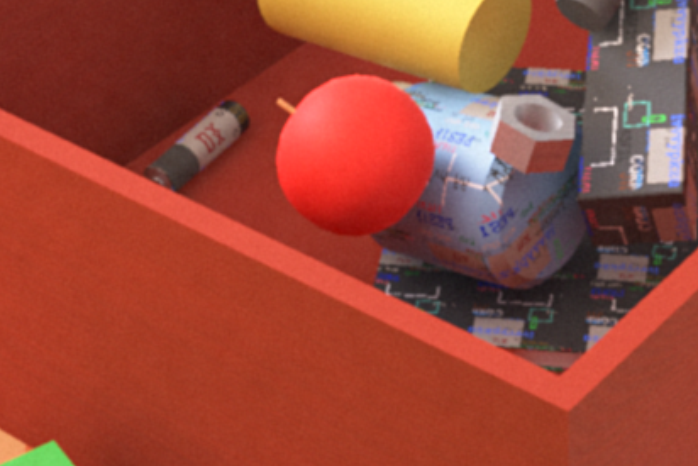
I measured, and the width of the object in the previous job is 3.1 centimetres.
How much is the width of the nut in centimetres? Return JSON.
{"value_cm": 3.3}
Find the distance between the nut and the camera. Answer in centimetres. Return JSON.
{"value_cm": 95.2}
